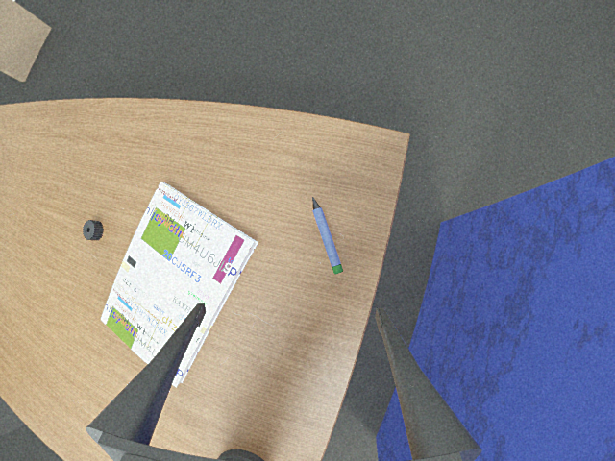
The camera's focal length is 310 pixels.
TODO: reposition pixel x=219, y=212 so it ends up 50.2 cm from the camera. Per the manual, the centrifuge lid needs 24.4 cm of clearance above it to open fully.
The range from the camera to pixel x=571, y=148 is 92.6 cm.
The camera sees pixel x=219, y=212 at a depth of 39 cm.
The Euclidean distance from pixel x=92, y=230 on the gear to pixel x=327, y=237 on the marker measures 36.1 cm.
